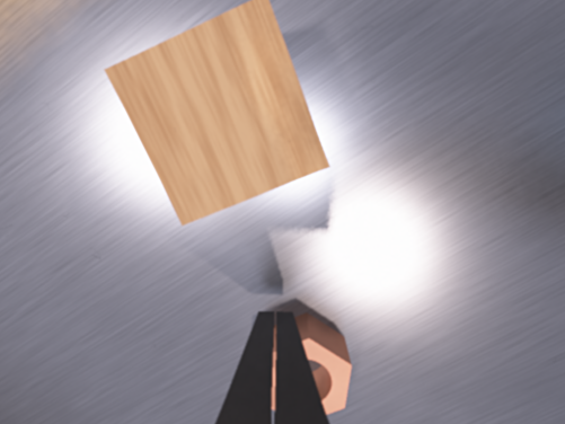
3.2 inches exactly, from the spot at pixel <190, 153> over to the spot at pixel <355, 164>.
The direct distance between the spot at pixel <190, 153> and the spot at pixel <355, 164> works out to 3.2 inches.
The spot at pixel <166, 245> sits 6.8 inches from the camera.
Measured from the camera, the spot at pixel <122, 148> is 6.3 inches away.
